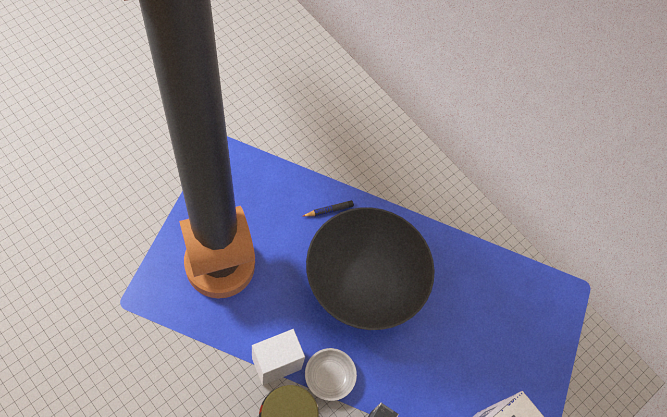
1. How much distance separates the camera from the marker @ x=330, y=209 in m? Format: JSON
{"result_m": 1.106}
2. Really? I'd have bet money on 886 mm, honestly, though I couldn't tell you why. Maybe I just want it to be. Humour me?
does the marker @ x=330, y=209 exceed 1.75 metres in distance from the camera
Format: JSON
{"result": false}
